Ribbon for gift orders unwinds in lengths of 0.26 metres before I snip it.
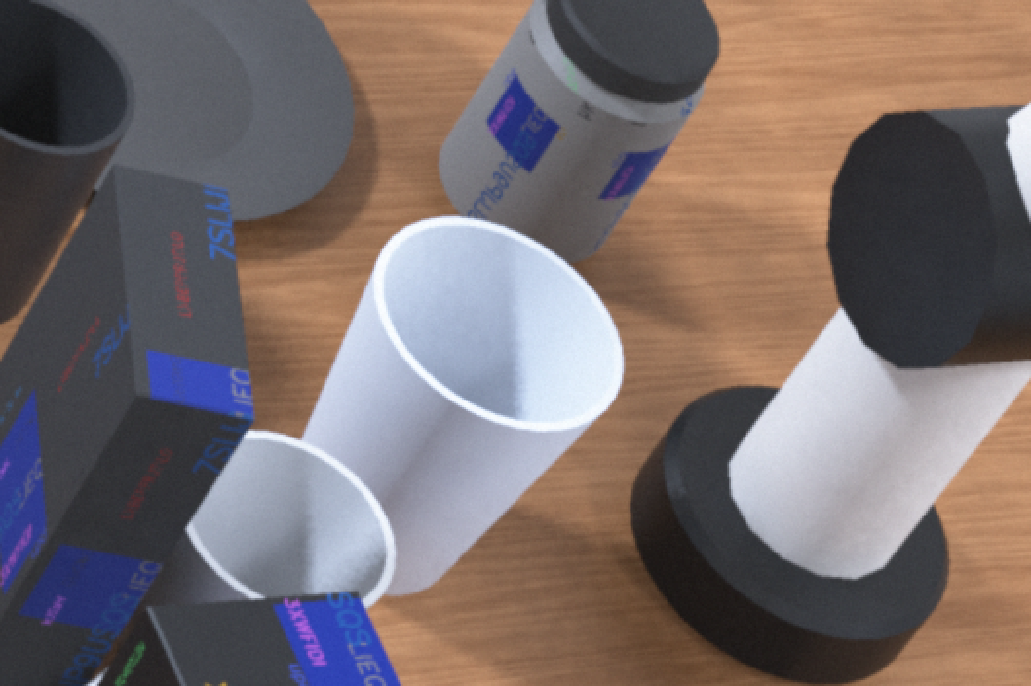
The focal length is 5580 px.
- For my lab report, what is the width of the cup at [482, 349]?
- The true width of the cup at [482, 349] is 0.1 metres.
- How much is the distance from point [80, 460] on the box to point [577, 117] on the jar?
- Straight-line distance, point [80, 460] on the box to point [577, 117] on the jar: 0.36 metres.
